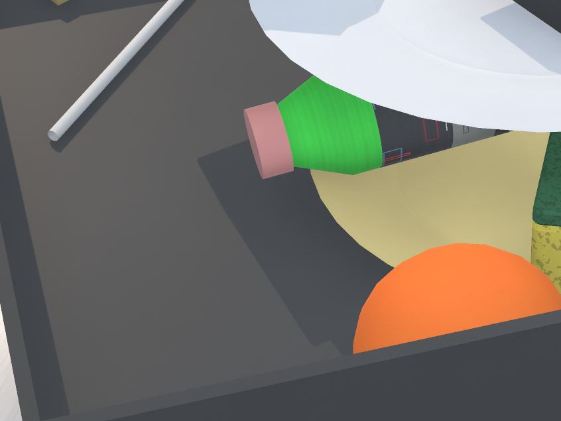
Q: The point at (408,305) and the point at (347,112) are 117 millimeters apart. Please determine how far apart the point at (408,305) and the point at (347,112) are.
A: 117 millimeters
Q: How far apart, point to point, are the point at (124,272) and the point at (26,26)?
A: ~161 millimeters
